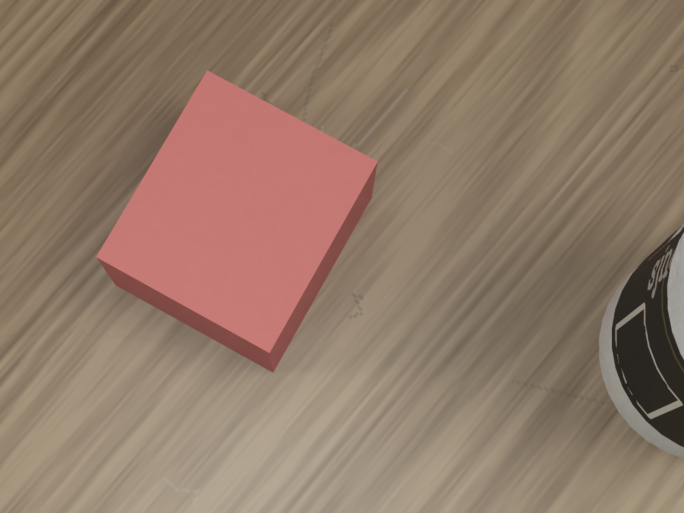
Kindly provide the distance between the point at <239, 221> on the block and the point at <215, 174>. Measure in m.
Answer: 0.011 m
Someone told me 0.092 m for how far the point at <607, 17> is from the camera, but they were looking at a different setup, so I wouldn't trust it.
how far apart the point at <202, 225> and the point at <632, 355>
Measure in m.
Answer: 0.089 m
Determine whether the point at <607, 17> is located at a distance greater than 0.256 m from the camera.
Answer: yes
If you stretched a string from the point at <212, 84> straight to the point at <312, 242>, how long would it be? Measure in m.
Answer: 0.039 m
